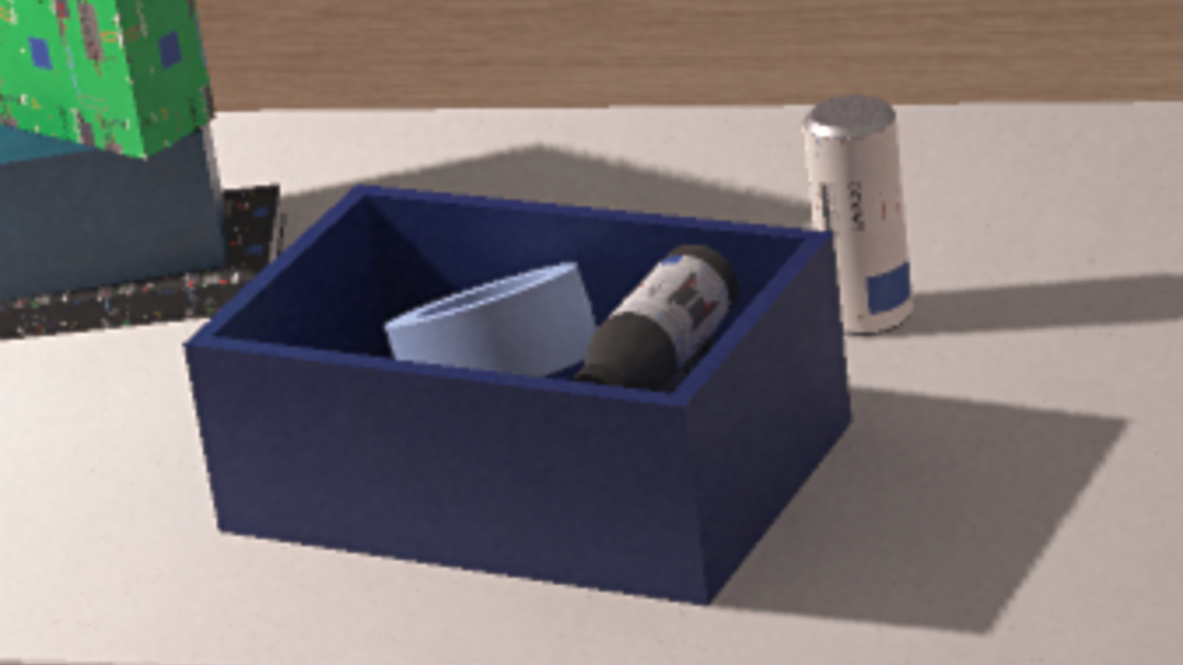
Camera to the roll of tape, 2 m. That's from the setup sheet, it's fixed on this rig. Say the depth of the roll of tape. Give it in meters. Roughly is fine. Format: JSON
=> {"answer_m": 2}
